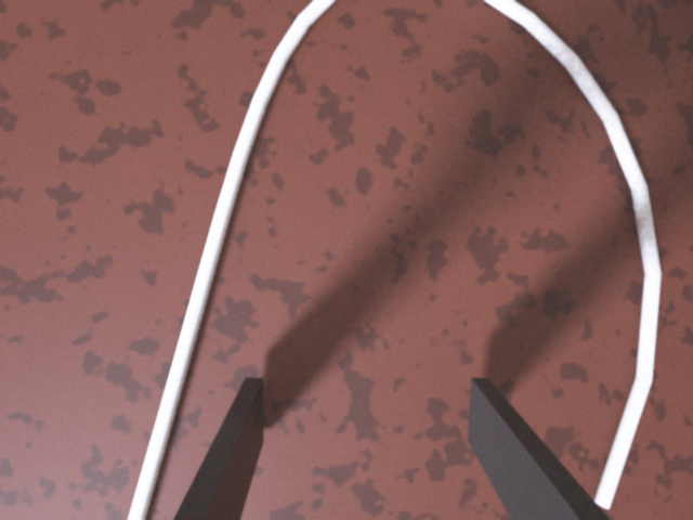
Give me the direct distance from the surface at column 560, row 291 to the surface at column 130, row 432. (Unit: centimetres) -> 14.1
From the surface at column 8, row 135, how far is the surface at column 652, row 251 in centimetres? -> 20.4
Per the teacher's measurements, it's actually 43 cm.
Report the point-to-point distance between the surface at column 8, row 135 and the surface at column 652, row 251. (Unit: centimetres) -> 43
